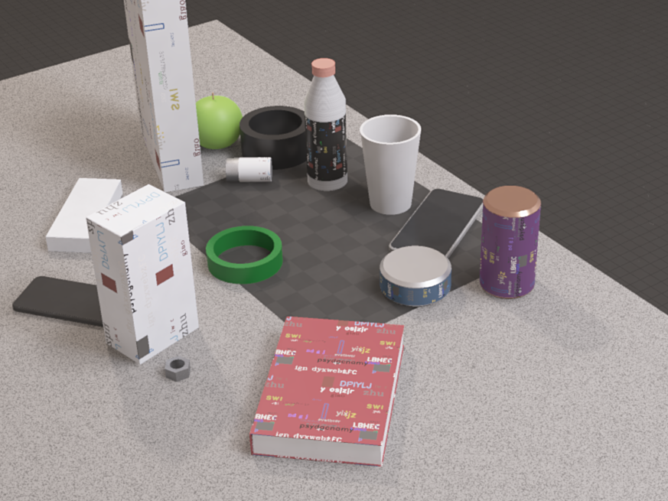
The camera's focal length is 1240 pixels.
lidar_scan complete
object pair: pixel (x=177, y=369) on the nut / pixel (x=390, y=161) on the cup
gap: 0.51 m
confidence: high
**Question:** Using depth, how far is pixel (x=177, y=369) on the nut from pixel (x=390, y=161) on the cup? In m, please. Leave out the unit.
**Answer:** 0.51

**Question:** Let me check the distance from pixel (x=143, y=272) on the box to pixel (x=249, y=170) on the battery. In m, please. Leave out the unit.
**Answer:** 0.49

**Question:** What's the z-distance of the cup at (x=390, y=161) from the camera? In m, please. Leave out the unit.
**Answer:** 1.98

